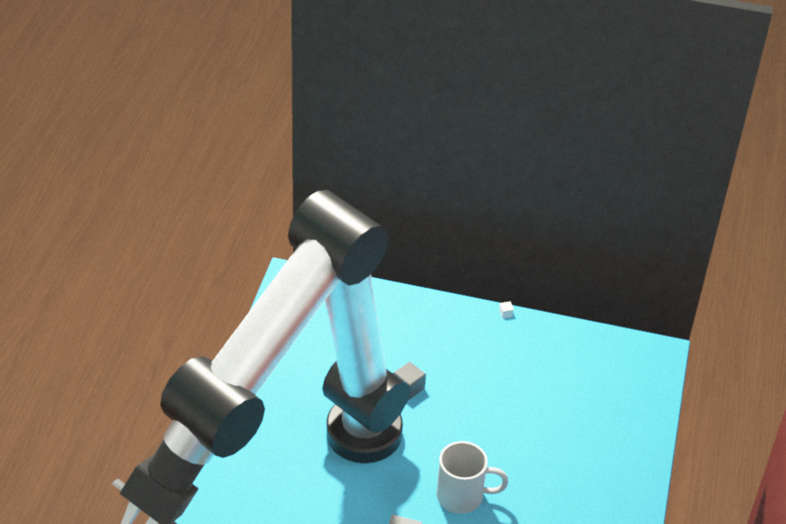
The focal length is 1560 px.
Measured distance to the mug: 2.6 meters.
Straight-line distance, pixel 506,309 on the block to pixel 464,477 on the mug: 0.5 meters.
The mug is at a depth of 2.6 meters.
